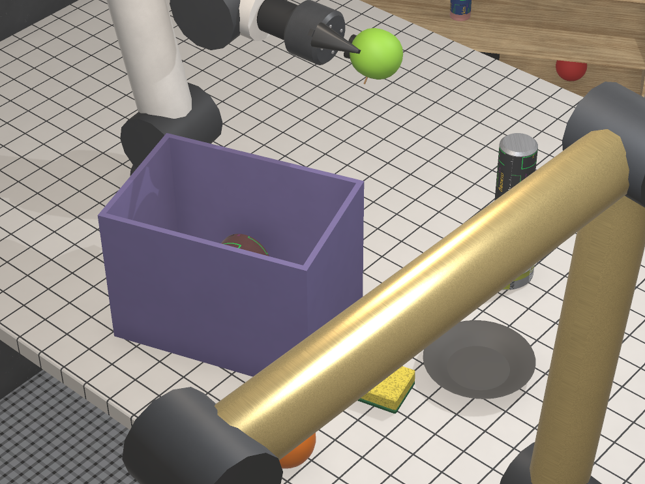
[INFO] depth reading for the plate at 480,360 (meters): 2.05
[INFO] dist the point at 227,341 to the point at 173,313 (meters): 0.08
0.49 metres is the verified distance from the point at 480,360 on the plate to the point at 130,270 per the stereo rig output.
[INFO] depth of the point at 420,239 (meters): 2.23
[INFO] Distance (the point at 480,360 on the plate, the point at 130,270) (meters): 0.49
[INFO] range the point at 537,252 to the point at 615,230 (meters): 0.15
